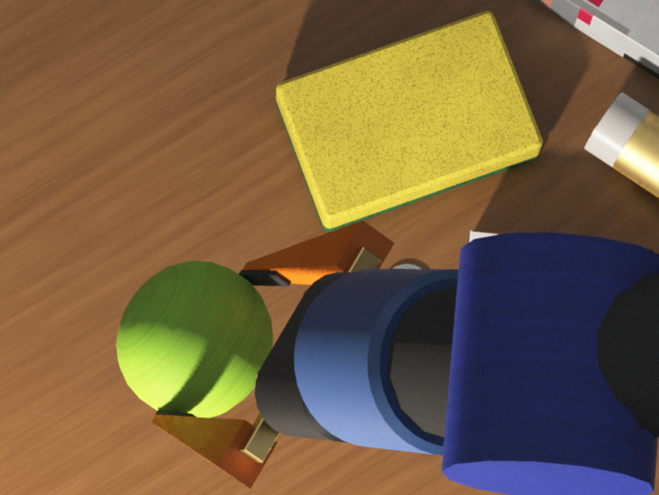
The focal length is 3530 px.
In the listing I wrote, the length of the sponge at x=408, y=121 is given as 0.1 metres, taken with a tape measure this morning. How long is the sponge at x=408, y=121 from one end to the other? 0.1 metres
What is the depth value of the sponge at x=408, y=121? 1.5 metres
